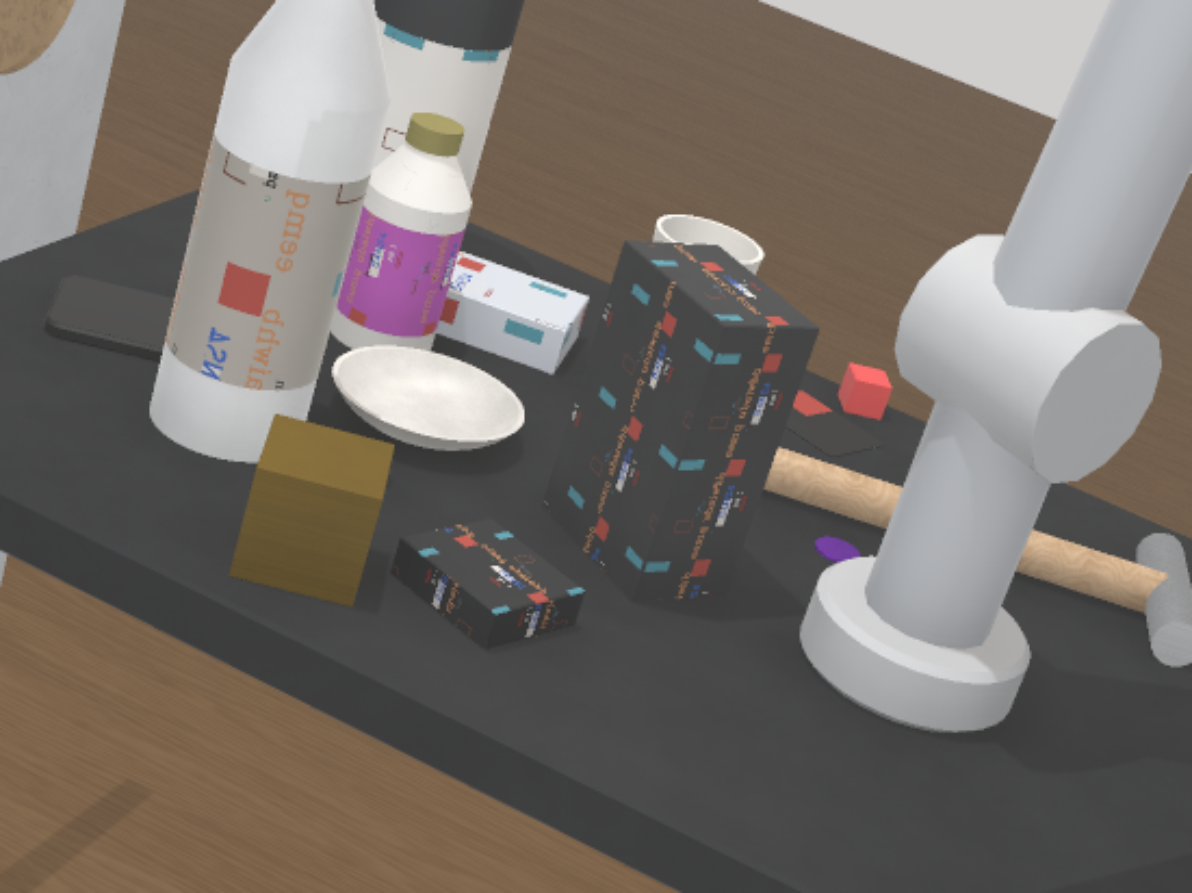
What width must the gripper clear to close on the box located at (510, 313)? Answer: Approximately 0.078 meters.
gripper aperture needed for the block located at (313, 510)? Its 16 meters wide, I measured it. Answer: That 16 meters doesn't fit this picture. I'd estimate 0.056 meters.
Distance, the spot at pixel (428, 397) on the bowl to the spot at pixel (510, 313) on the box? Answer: Roughly 0.098 meters.
